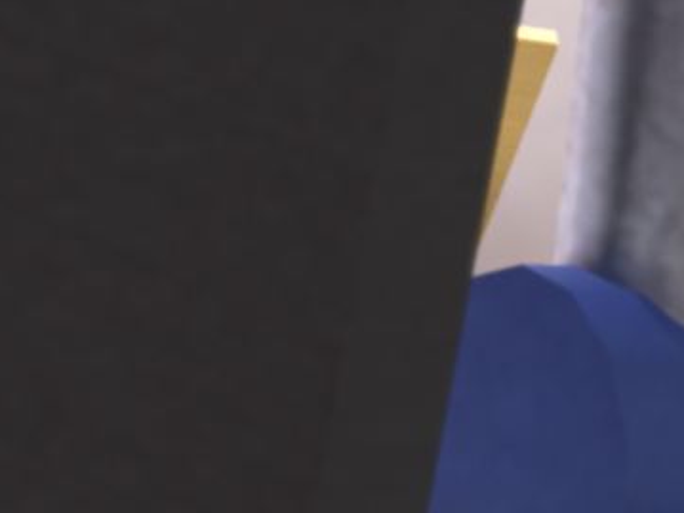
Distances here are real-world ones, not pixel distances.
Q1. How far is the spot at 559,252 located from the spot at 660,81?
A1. My estimate is 4.9 centimetres.

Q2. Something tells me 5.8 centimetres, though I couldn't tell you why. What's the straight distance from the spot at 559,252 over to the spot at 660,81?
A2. I get 4.9 centimetres.

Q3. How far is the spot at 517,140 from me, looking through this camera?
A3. Close to 149.1 centimetres.

